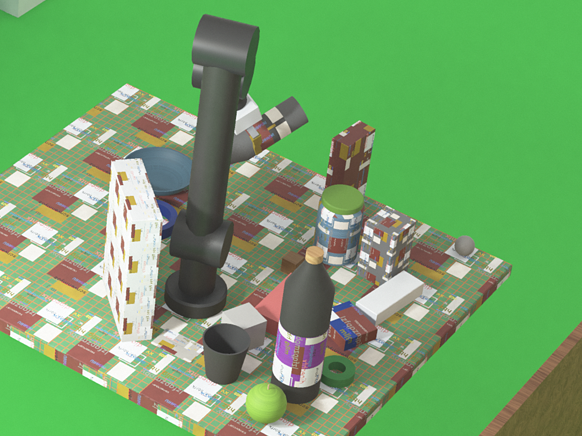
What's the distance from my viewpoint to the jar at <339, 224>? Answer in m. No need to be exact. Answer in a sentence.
The camera is 4.2 m from the jar at <339, 224>.
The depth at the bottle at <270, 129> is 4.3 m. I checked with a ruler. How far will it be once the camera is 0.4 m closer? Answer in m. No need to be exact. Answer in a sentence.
It works out to 3.9 m.
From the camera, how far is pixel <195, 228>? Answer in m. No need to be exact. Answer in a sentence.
The depth is 4 m.
